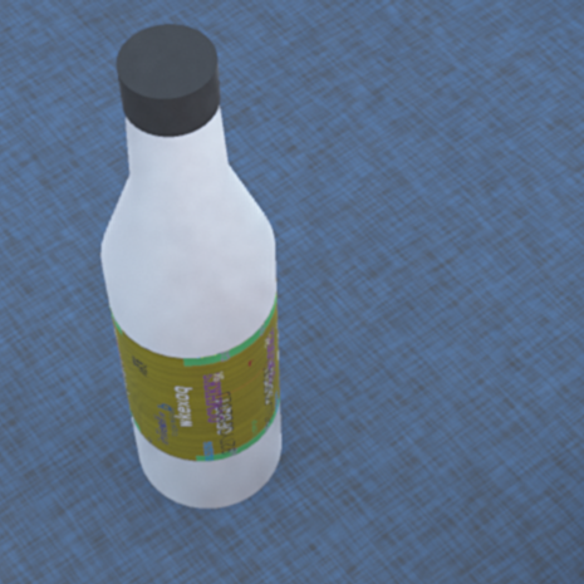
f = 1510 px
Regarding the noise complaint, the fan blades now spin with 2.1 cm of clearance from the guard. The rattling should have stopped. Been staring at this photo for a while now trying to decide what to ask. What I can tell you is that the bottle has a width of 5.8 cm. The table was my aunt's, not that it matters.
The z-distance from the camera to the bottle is 49.6 cm.
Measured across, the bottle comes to 5.8 cm.
